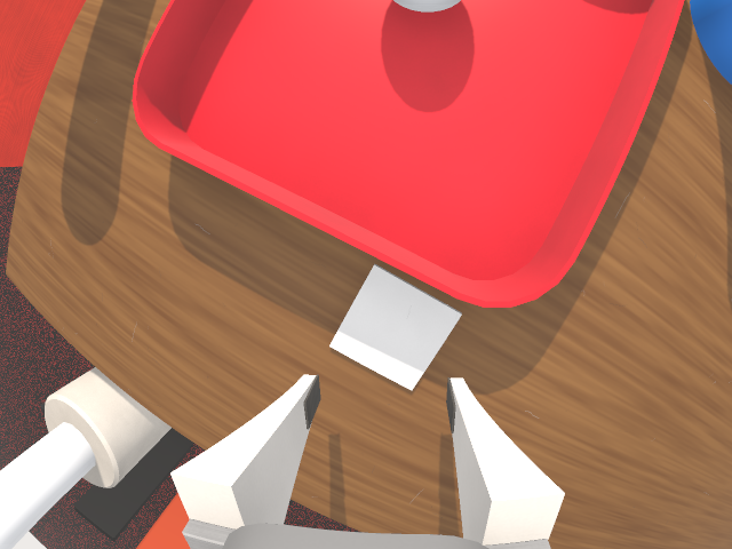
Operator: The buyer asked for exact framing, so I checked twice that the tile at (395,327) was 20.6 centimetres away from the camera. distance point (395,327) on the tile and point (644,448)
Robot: It comes to 20.7 centimetres.
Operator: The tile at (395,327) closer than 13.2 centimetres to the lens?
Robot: No
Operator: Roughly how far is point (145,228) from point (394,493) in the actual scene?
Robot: It comes to 24.3 centimetres.
